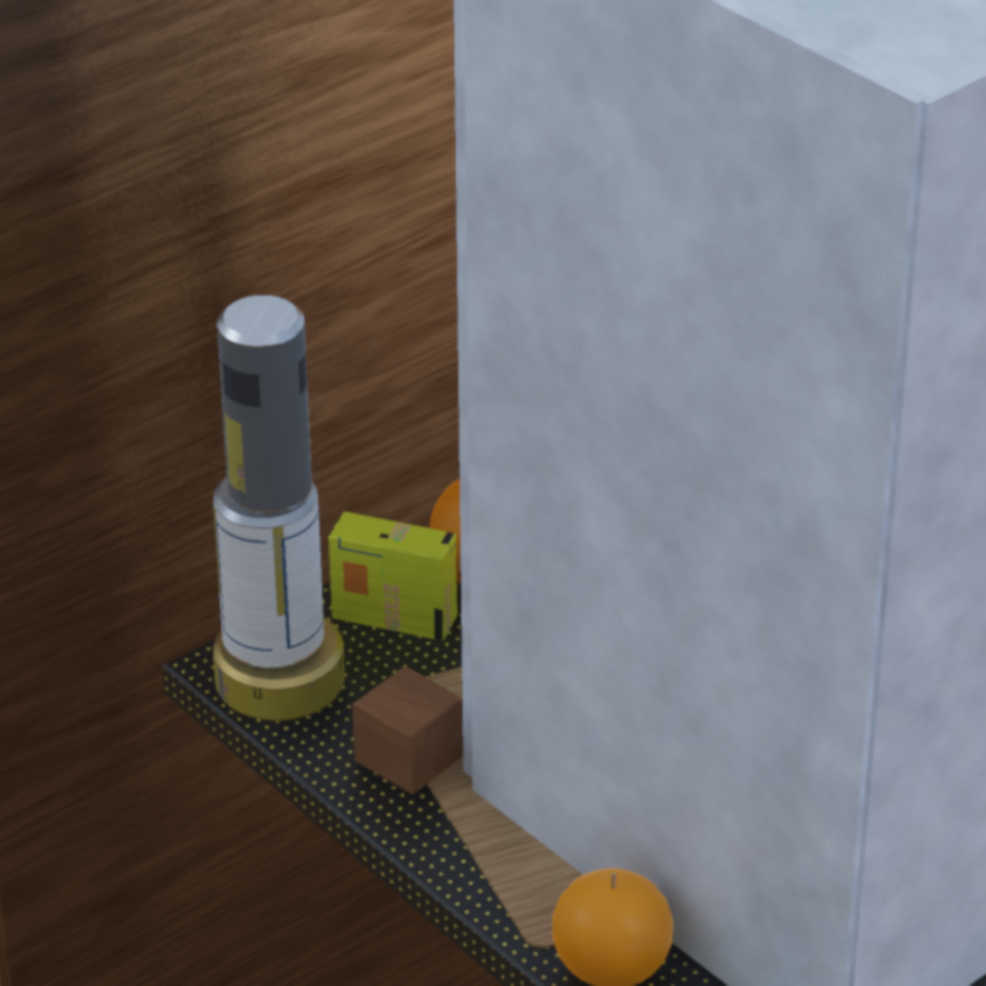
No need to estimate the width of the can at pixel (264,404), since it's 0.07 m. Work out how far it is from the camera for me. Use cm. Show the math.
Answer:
Actual size ≈ 7.0 cm (as stated)
Edge pixels: (222, 406), (307, 402)
Size in pixels = √((307 - 222)² + (406 - 402)²) = 85 px
Focal length ≈ 3330 px
Depth = focal length × actual size / size in pixels = 3330 × 7.0 / 85 = 274.2 cm
